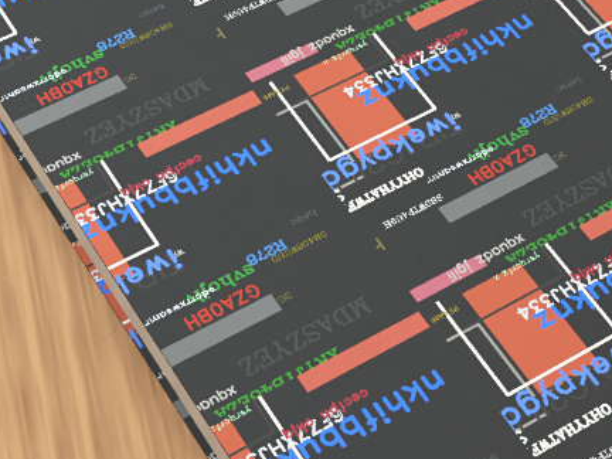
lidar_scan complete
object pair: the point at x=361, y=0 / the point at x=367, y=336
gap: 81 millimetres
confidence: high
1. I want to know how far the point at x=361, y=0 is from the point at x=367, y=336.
81 millimetres
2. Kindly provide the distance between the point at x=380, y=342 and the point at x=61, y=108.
82 millimetres
